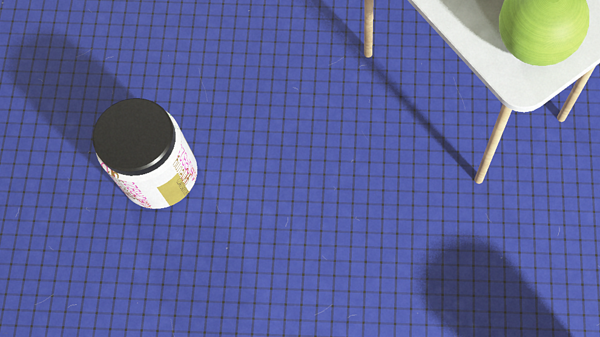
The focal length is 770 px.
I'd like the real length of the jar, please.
0.117 meters

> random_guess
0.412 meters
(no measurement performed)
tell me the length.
0.117 meters

